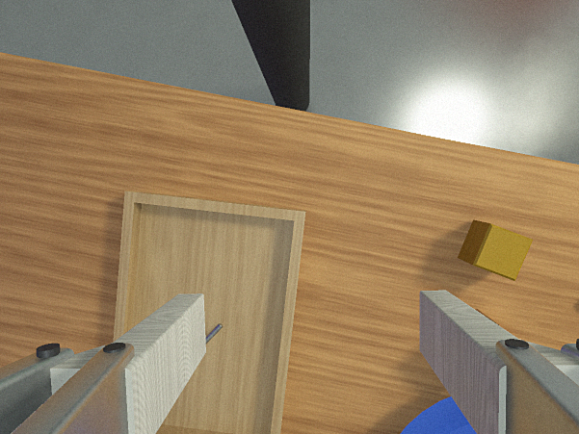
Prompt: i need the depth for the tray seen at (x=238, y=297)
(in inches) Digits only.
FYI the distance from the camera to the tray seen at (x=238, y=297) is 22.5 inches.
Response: 22.5

